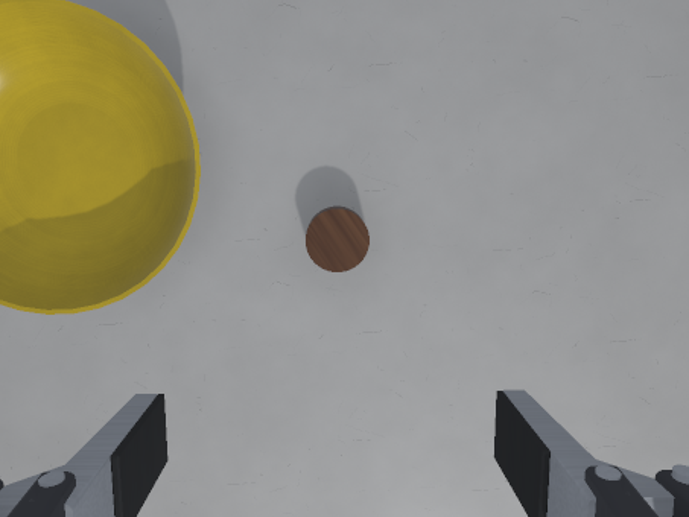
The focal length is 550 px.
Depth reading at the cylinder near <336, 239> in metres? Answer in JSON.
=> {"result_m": 0.362}
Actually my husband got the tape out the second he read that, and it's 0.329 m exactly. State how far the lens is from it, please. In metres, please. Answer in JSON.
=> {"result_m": 0.329}
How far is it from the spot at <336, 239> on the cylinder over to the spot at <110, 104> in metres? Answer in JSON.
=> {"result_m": 0.159}
